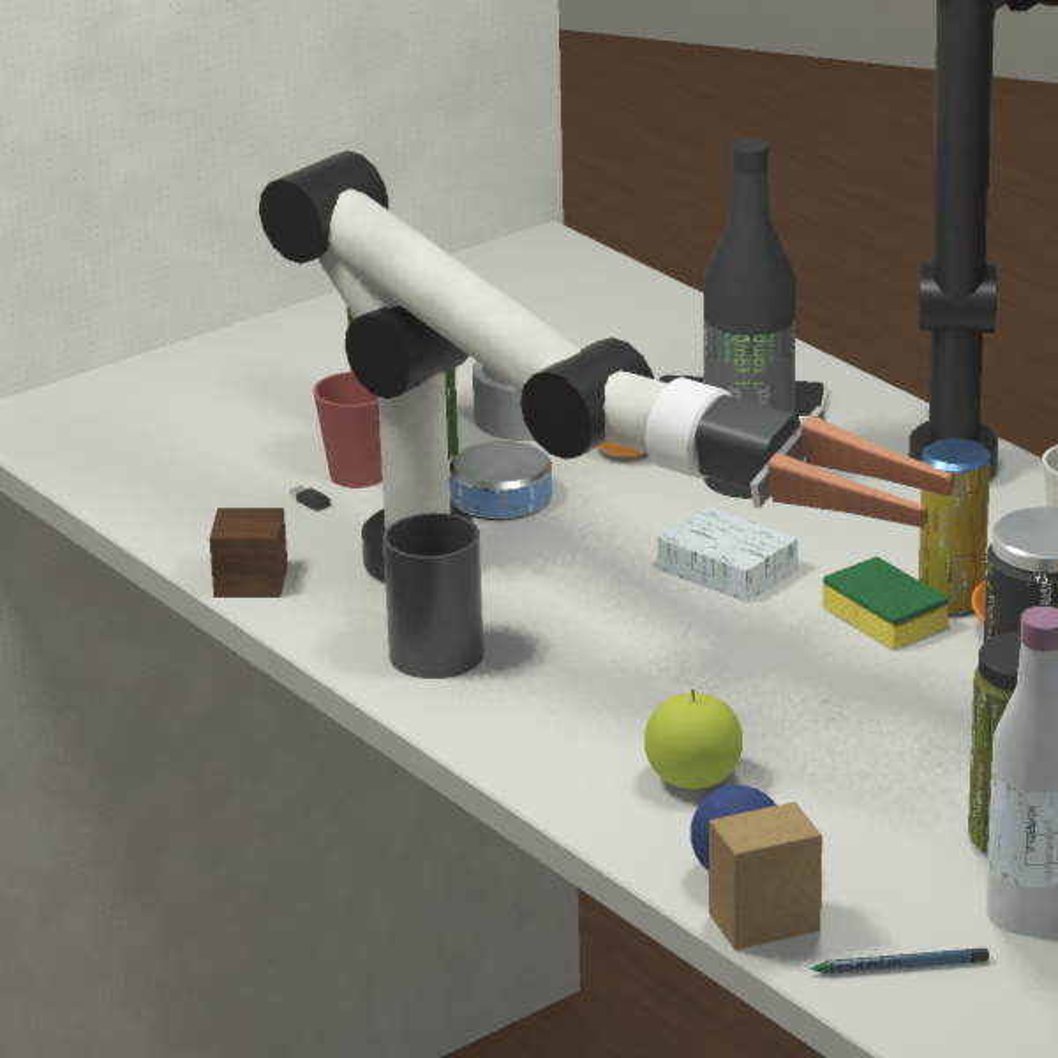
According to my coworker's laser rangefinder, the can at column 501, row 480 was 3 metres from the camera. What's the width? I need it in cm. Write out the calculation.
Depth = 300.0 cm, as given
Endpoints: (450, 480), (551, 480)
Apparent size = 551 - 450 = 101 px
Focal length: about 3590 px
Actual size = depth * apparent size / focal length = 300.0 * 101 / 3590 = 8.4 cm
